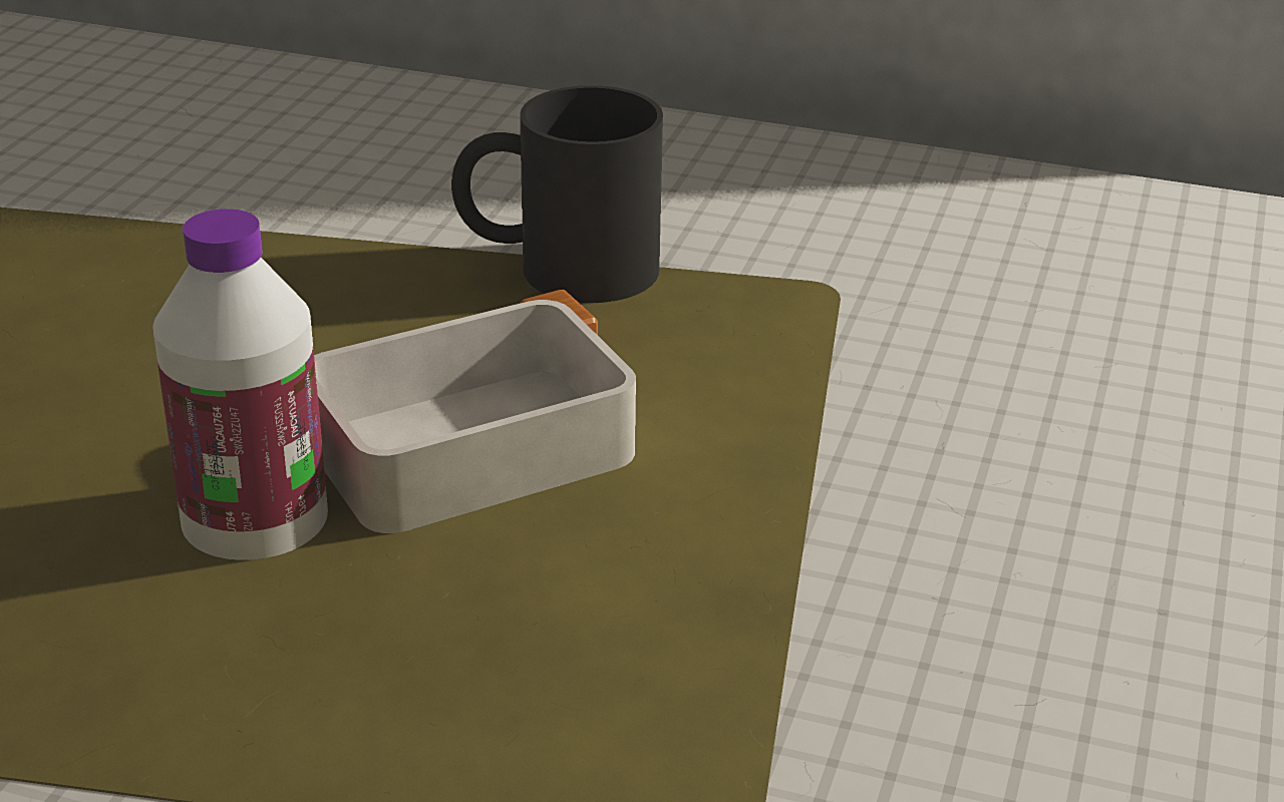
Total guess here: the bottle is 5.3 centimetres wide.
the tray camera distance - 91.5 centimetres
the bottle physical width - 6.2 centimetres
